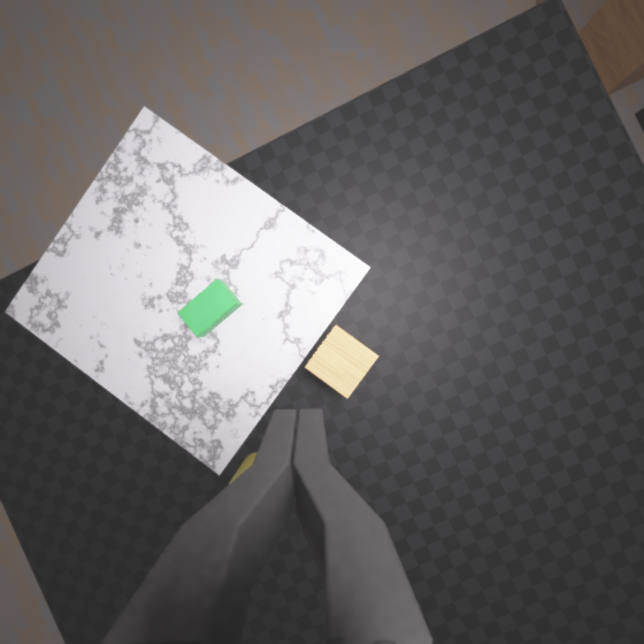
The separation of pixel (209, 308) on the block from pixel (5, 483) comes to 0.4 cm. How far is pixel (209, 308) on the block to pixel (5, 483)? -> 0.4 cm can't be right. It looks like about 0.4m.
